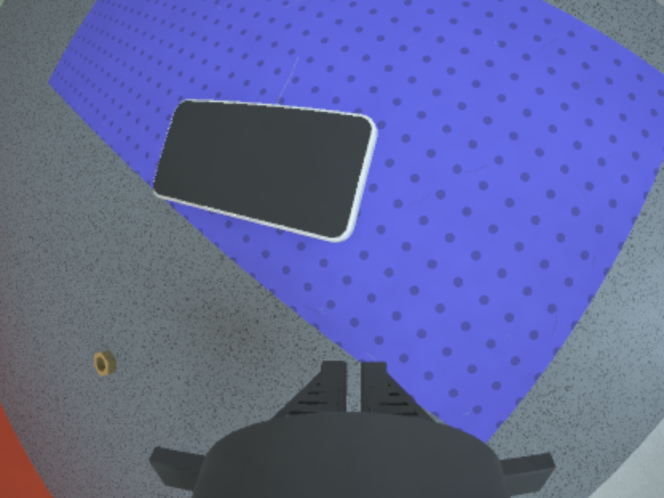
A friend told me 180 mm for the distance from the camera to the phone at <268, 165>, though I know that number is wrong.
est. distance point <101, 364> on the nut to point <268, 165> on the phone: 224 mm
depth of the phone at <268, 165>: 223 mm
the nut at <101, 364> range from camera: 274 mm
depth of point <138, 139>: 275 mm
